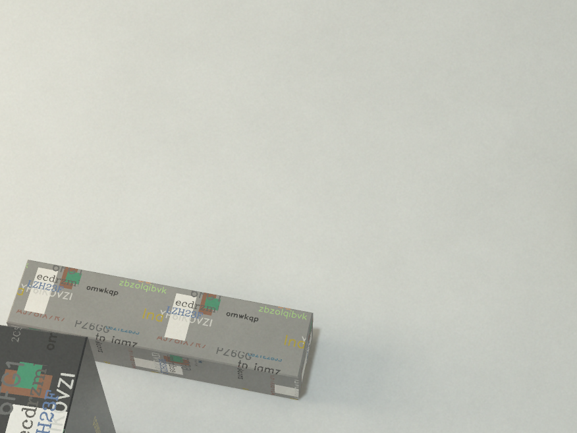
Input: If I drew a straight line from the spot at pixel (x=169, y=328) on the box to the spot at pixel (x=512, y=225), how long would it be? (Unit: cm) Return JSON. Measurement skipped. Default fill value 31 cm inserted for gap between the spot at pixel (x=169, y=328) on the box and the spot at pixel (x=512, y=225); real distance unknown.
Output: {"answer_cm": 24.3}
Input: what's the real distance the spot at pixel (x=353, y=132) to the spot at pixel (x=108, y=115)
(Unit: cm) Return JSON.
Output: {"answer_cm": 17.1}
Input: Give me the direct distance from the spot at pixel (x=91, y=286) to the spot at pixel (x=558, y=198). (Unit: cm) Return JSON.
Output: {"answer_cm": 31.8}
